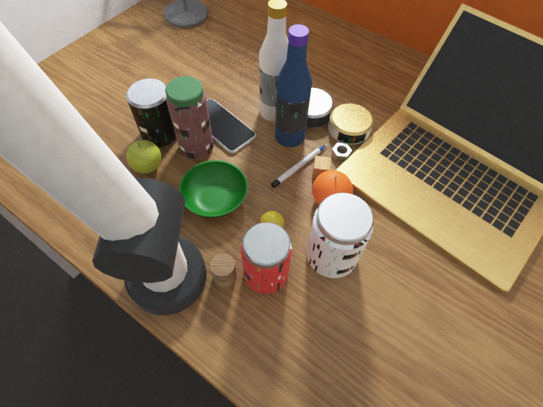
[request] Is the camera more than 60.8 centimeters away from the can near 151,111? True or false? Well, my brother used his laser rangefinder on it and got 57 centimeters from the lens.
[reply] false
